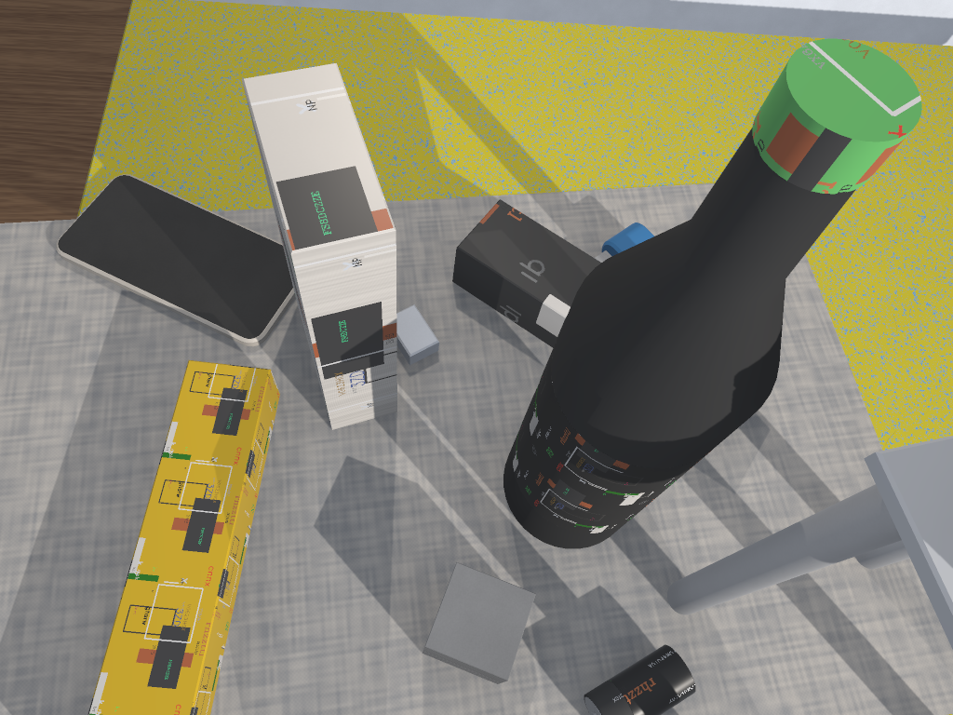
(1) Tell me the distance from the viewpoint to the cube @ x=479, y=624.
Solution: 13.8 in
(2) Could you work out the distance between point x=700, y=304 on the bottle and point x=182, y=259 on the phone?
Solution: 13.9 in
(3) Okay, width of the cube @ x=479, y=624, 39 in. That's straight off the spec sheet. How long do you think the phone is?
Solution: 5.8 in
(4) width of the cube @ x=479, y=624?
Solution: Roughly 1.6 in. The 39 in figure must have the wrong number or unit.
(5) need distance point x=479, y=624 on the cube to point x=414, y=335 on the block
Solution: 6.8 in
